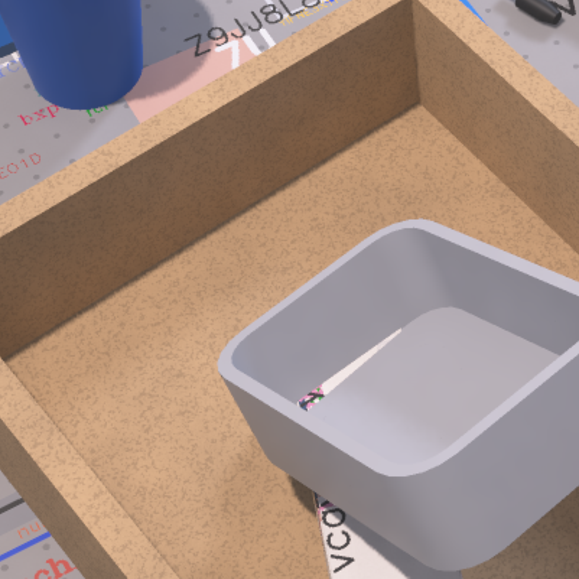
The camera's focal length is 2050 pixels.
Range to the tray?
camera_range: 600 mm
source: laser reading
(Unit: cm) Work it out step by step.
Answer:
Distance from the camera ≈ 60.0 cm (from the question)
So the depth is 60.0 cm.
